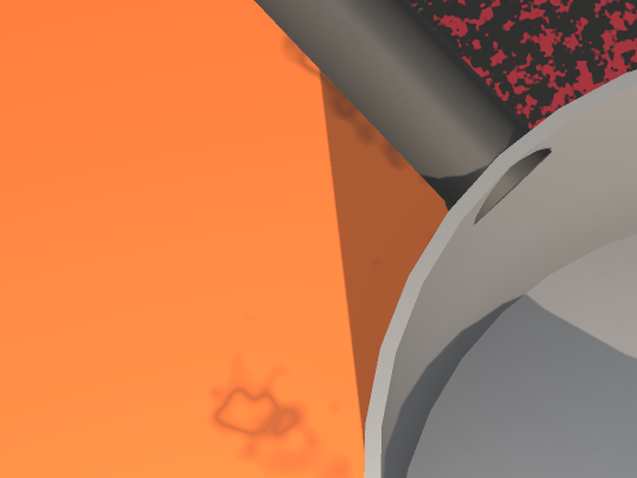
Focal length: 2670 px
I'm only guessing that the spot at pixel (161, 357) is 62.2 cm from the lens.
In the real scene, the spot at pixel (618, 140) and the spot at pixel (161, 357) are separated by 12.1 cm, point to point.
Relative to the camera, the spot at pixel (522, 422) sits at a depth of 58.2 cm.
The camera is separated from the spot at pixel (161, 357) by 59.4 cm.
